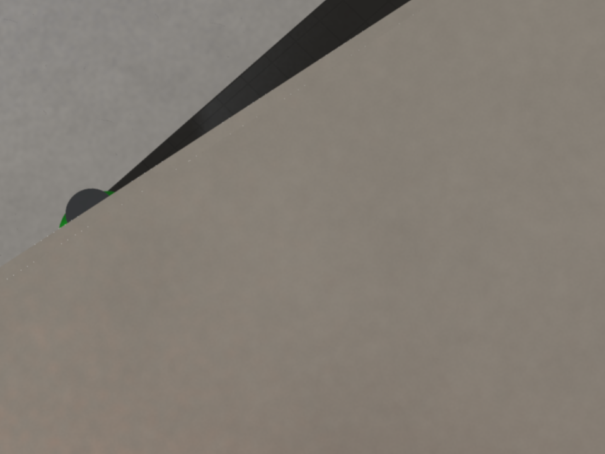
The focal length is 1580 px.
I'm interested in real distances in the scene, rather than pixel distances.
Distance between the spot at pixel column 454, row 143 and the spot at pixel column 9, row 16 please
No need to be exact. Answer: 157 cm
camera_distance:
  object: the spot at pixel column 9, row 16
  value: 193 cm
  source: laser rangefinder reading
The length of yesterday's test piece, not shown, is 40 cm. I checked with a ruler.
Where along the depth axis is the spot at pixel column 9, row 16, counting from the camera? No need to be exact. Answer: 193 cm
